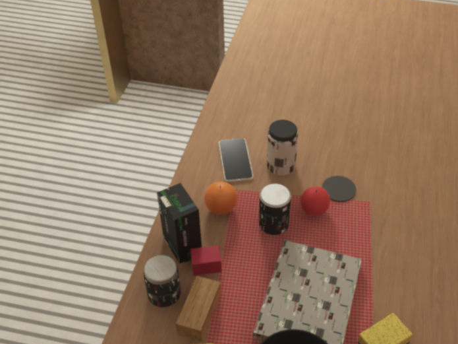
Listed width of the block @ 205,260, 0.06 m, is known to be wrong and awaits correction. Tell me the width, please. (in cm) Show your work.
Depth ≈ 140.7 cm
Edge pixels: (192, 262), (220, 258)
Size in the image = √((220 − 192)² + (262 − 258)²) = 28 px
Focal length ≈ 630 px
True size = depth × size in the image ÷ focal length = 140.7 × 28 ÷ 630 = 6.3 cm
